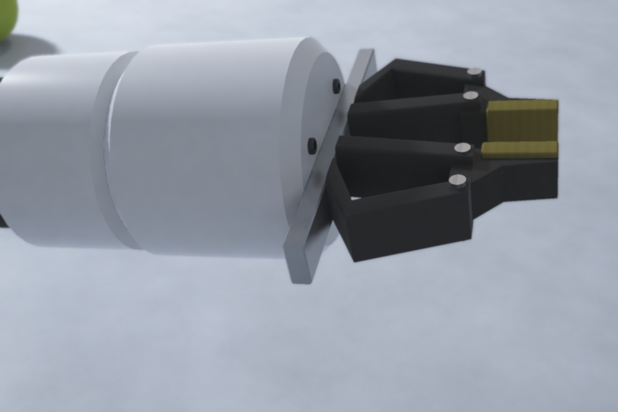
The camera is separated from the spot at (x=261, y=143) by 222 millimetres.
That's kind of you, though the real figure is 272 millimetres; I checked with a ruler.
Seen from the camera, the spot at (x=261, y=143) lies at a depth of 272 millimetres.
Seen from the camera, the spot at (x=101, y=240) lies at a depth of 317 millimetres.
